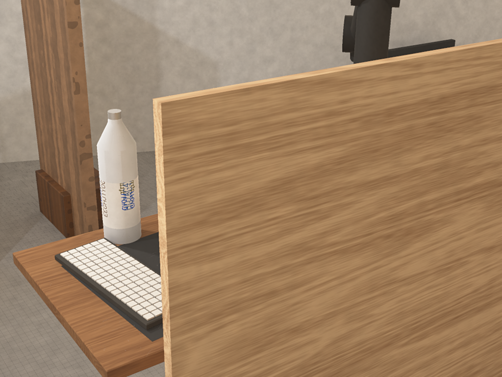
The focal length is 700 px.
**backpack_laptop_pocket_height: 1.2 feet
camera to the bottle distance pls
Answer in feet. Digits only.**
5.2

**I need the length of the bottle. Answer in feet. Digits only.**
1

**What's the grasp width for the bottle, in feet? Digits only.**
0.3

